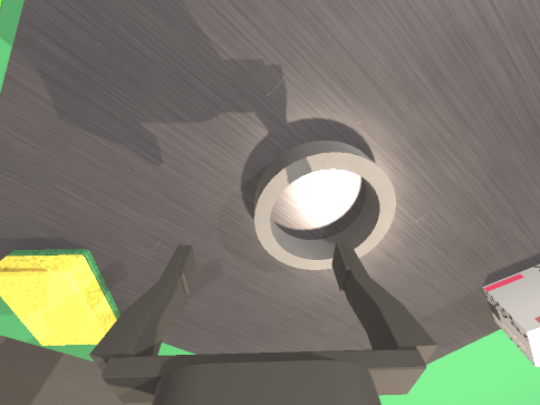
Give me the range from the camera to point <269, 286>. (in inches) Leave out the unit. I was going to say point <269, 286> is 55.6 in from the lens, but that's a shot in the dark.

9.3

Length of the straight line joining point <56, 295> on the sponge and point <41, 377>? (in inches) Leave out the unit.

13.3

